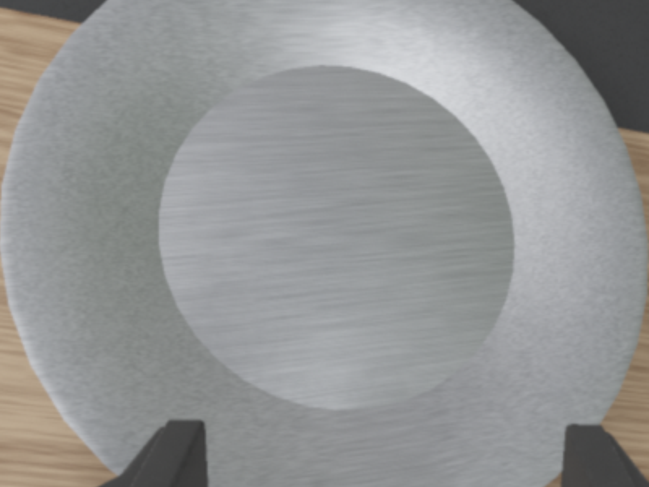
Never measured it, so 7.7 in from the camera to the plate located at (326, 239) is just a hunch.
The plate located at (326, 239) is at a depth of 13.6 in.
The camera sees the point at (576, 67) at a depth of 14.6 in.
